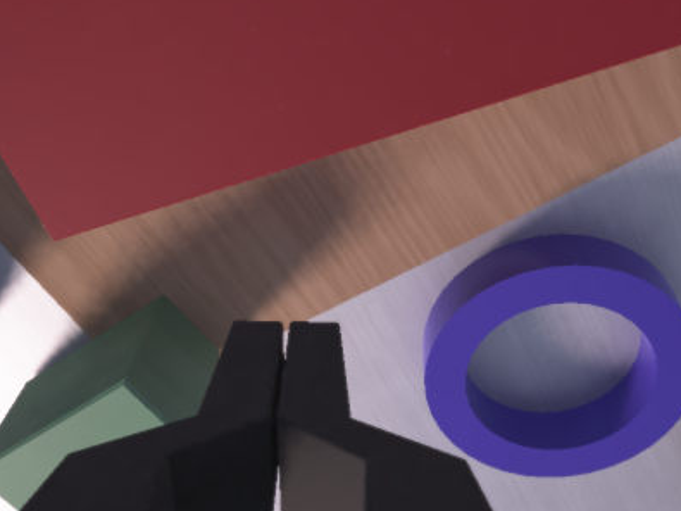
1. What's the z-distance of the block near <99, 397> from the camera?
Along the camera's viewing axis, the block near <99, 397> is 28.7 cm out.
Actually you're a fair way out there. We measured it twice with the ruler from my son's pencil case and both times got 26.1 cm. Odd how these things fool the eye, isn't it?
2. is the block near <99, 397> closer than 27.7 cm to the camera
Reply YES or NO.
YES
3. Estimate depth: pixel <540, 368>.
The distance between the lens and pixel <540, 368> is 31.2 cm.
